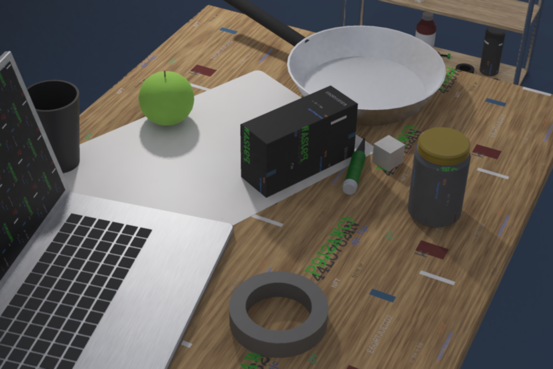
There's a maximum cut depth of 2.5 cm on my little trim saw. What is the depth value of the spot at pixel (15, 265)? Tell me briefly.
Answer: 118.2 cm from the camera.
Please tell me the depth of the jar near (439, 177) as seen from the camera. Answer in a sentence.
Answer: The camera is 121.1 cm from the jar near (439, 177).
